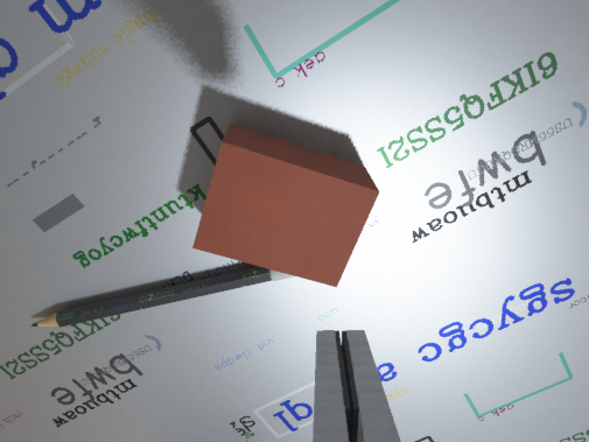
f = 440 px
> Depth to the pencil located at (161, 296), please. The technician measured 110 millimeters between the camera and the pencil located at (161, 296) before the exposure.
110 millimeters.
